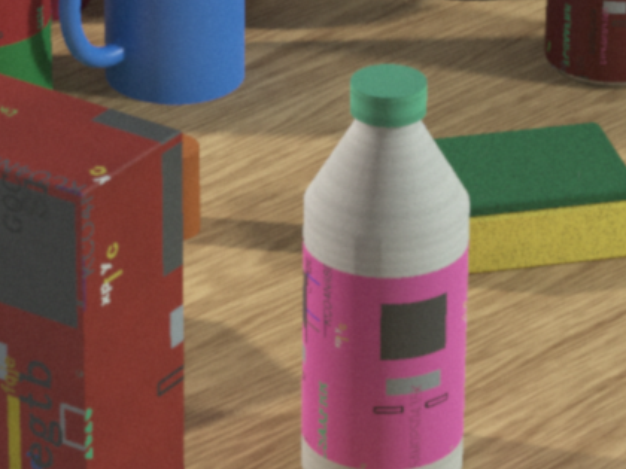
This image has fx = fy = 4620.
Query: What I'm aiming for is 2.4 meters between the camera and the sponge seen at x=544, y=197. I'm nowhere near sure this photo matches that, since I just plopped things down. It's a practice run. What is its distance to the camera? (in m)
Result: 2.02 meters.
